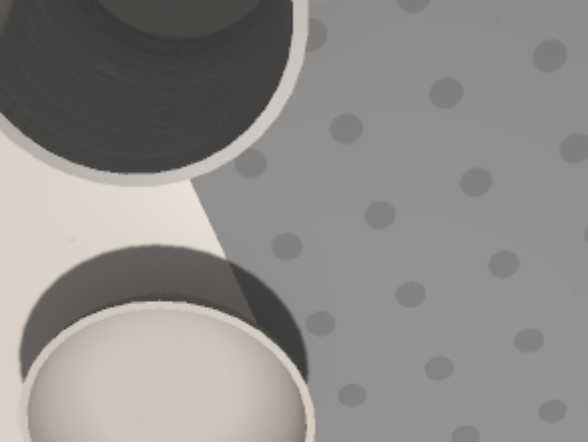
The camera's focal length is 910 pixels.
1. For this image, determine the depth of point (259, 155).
Approximately 30.9 cm
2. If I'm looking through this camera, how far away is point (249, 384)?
Approximately 34.8 cm
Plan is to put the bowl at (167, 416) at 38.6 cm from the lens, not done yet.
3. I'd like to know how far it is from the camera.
Approximately 35.5 cm
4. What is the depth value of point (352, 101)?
Approximately 30.1 cm
